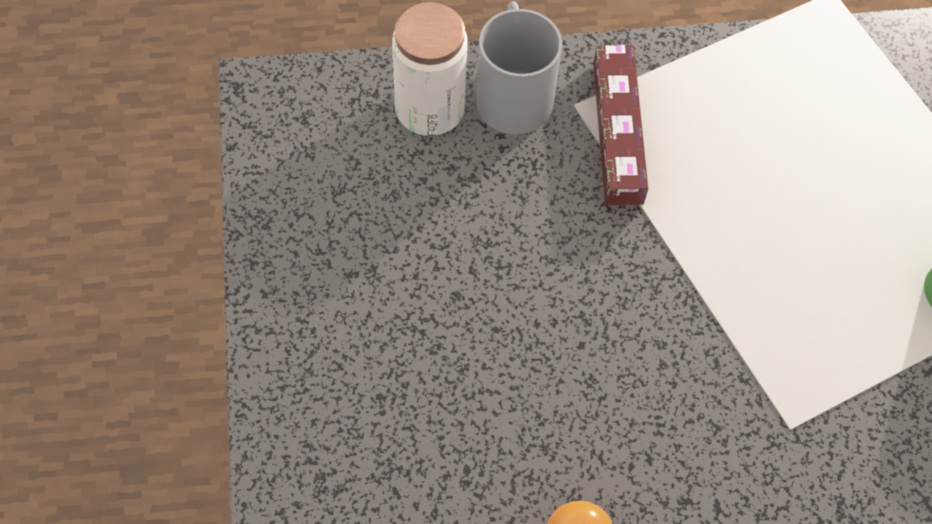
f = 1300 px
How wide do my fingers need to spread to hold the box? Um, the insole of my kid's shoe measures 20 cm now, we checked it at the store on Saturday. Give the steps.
Depth ≈ 140.7 cm
Edge pixels: (598, 127), (641, 123)
Size in pixels = √((641 − 598)² + (127 − 123)²) = 43 px
Actual size = depth × size in pixels / focal length = 140.7 × 43 / 1300 = 4.7 cm
